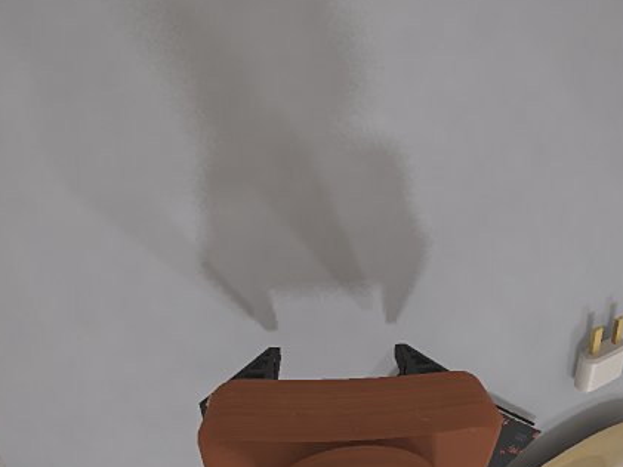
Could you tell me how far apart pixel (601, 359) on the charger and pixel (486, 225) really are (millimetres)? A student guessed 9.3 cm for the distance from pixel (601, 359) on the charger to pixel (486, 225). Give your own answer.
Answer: 127
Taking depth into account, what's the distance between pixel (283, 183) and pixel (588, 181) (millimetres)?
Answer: 162
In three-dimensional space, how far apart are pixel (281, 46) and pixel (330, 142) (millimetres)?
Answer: 46
